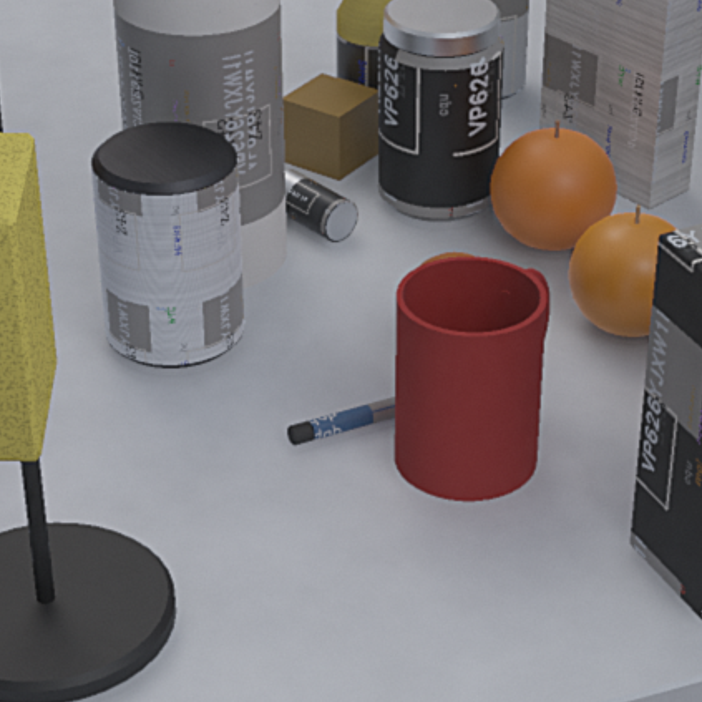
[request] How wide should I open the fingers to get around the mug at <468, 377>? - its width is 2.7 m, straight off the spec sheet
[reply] I think there's been a mix-up: it looks like 2.7 in, not 2.7 m.
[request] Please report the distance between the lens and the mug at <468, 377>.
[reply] Somewhere near 36.6 in.
